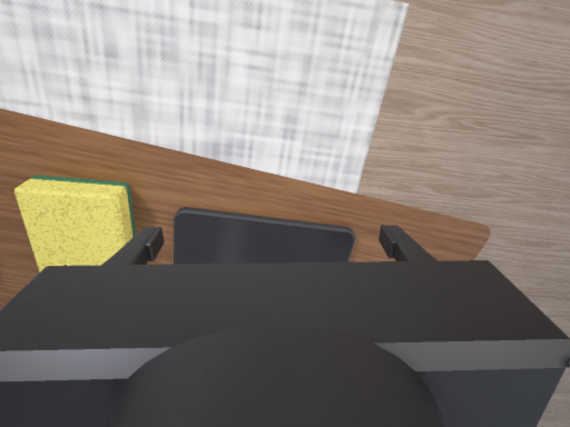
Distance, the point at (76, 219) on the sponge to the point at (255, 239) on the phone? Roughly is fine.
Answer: about 5 inches
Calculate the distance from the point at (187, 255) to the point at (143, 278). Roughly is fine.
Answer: about 8 inches
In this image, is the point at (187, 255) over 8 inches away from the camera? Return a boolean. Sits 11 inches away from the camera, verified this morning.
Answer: true
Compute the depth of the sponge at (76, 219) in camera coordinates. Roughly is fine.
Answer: about 9 inches
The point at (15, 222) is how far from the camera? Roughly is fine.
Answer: about 11 inches
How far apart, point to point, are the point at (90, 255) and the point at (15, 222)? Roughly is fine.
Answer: about 3 inches
